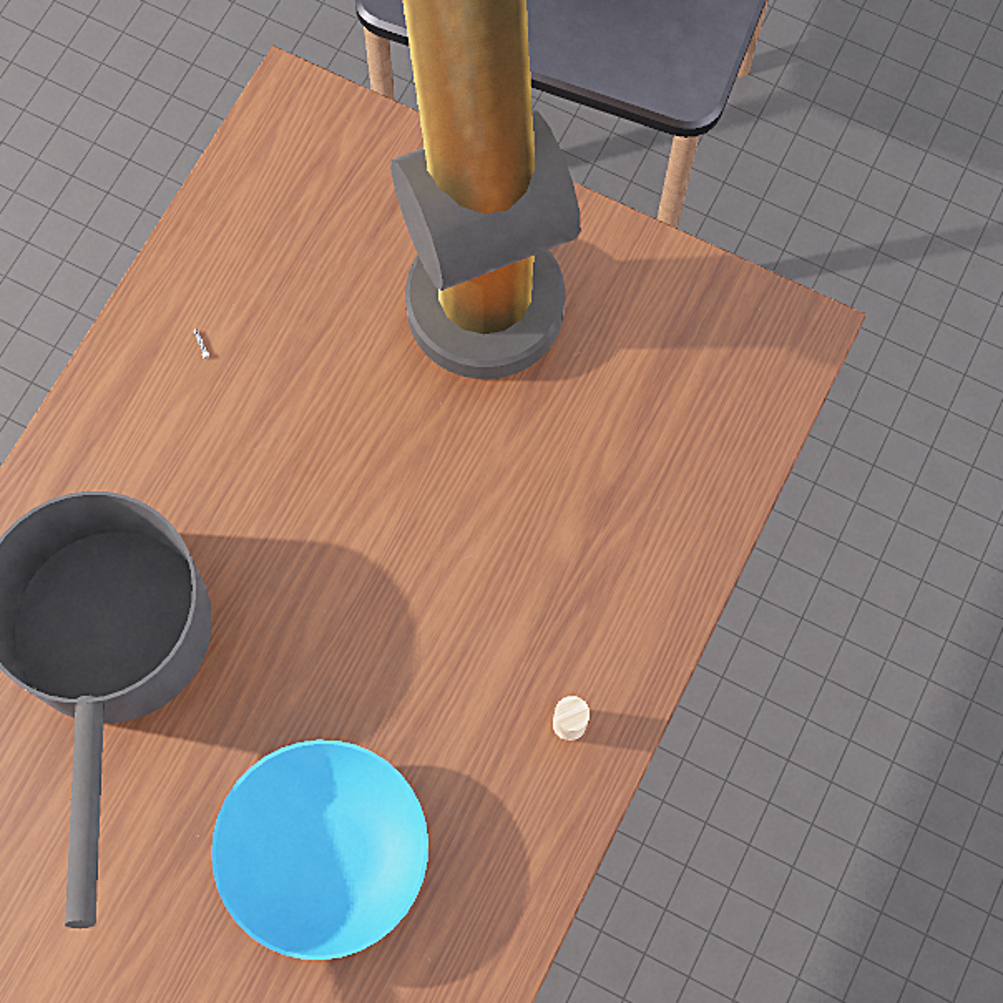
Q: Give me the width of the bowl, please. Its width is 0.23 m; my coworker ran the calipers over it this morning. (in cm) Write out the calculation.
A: Physical size ≈ 23.0 cm (your figure)
No estimate is needed, so the answer is 23.0 cm.
